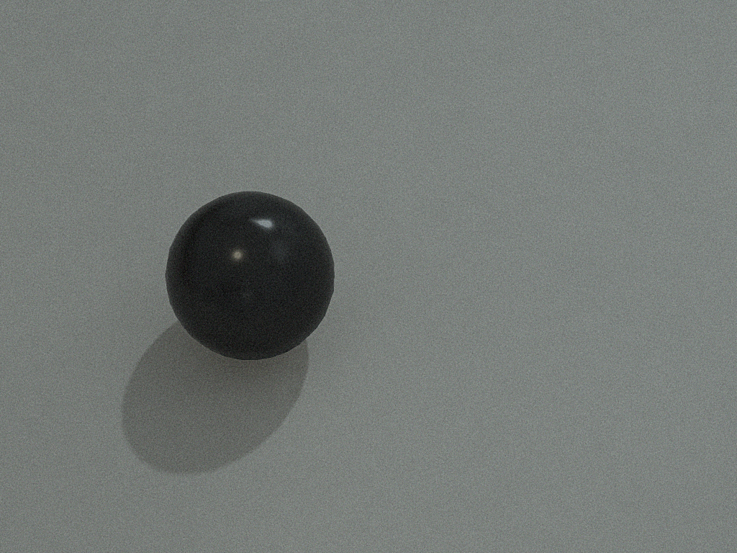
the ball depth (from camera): 258 millimeters.
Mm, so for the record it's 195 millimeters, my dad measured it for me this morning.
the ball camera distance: 195 millimeters.
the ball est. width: 29 millimeters.
